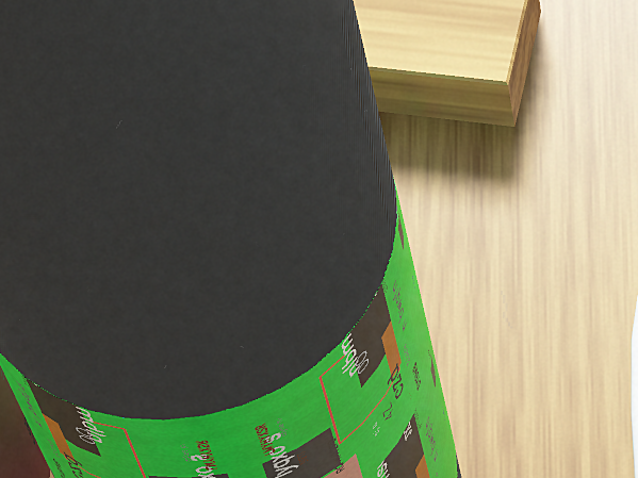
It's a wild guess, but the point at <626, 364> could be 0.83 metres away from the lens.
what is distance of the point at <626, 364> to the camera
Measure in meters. Around 0.767 metres.
